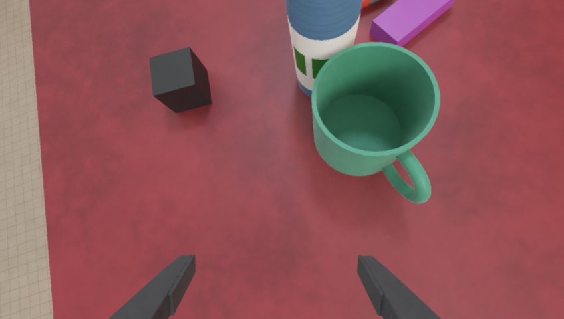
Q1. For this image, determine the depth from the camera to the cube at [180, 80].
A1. About 248 mm

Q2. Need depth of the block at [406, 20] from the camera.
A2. About 256 mm

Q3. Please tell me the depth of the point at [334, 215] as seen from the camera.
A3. About 243 mm

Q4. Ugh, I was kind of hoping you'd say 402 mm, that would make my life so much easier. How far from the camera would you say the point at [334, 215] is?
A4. About 243 mm

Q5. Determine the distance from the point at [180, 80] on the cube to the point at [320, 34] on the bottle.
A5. About 141 mm

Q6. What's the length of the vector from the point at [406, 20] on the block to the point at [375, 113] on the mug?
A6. About 95 mm

